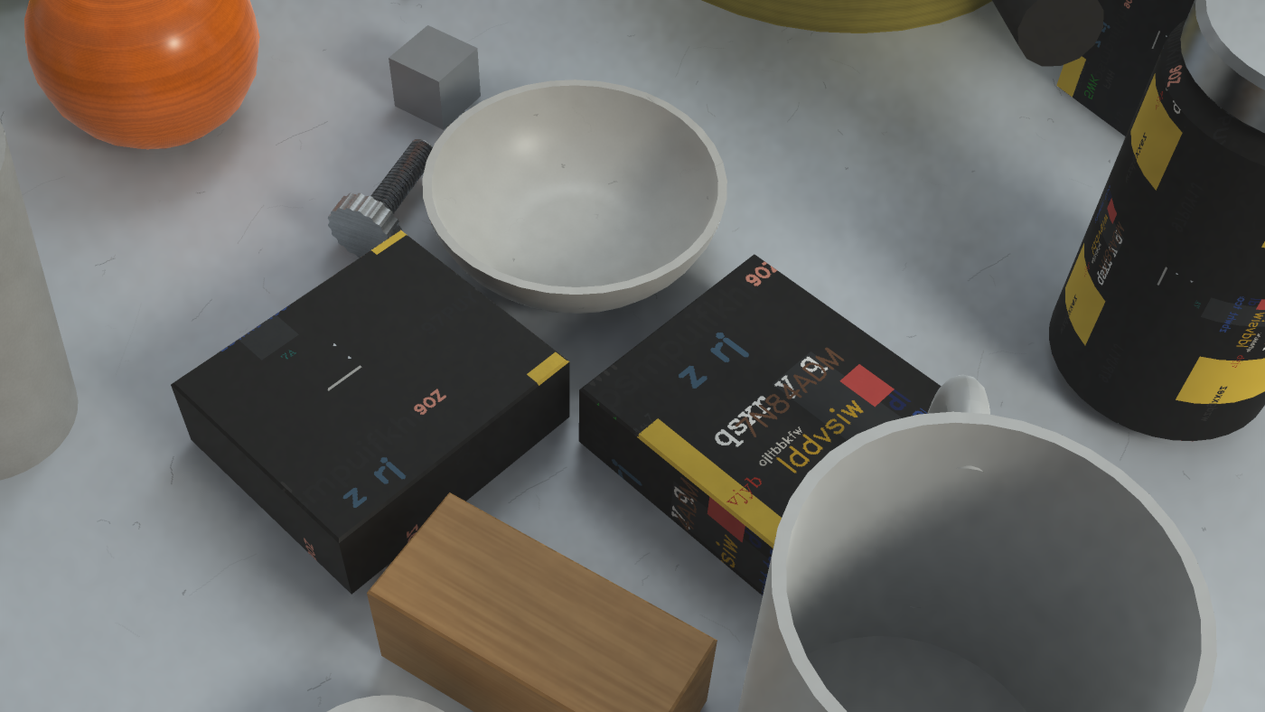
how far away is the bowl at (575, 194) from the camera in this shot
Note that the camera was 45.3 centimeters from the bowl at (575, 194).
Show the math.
Distance from the camera = 45.3 cm (from the question)
No estimate is needed, so the answer is 45.3 cm.
